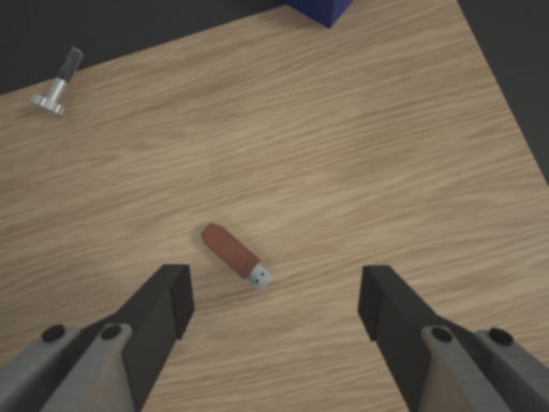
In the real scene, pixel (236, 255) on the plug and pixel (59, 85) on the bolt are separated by 17.8 cm, point to point.
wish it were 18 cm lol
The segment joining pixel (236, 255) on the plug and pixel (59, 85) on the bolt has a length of 17.8 cm.
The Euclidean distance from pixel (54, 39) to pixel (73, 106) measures 6.8 cm.
